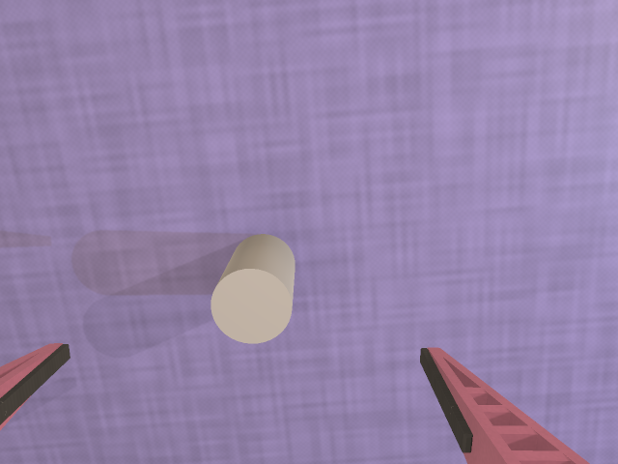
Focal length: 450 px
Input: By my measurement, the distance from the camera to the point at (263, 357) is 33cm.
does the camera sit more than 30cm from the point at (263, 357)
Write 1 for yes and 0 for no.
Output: 1
